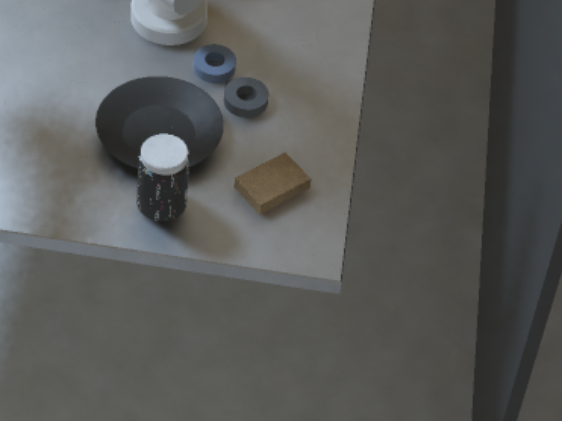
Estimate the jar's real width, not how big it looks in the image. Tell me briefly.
Just about 7 cm.
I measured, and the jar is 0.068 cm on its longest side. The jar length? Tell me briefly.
That 0.068 cm doesn't fit this picture. I'd estimate 13 cm.
